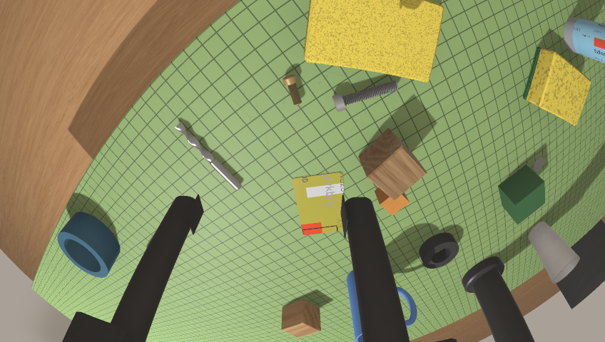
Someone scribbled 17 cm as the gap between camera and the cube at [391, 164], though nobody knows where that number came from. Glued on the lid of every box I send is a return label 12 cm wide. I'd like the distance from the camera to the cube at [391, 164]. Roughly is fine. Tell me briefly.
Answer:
Maybe 22 cm.
